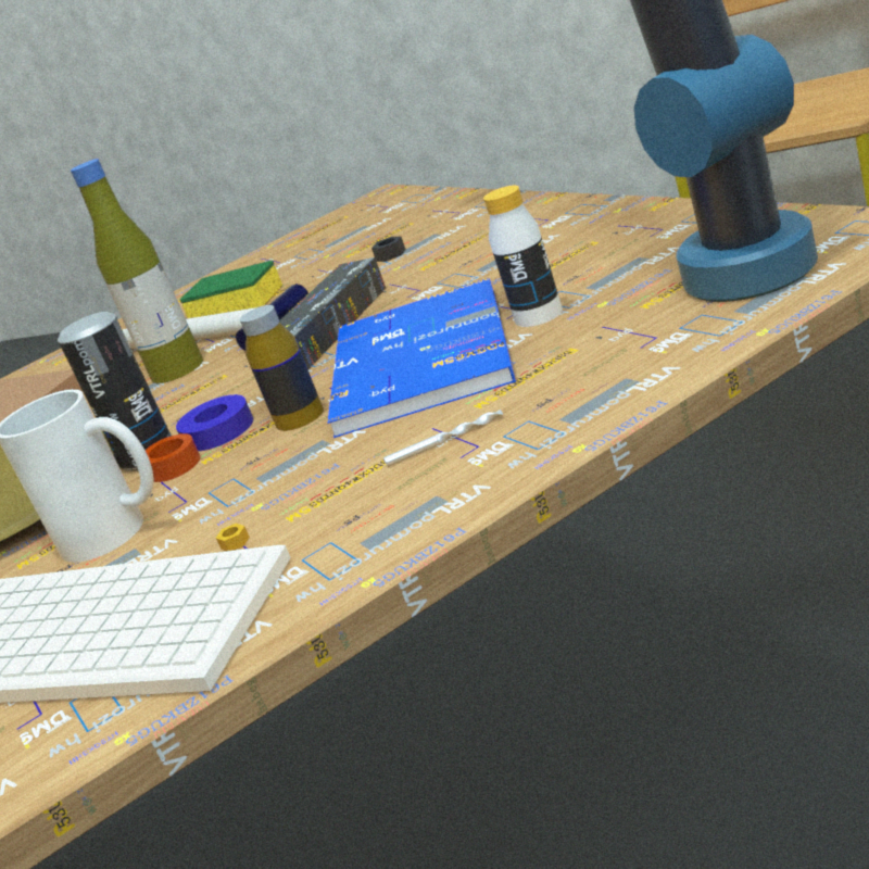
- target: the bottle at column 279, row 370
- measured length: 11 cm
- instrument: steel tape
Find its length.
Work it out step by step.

Physical span = 11.0 cm, as given
Answer: 11.0 cm
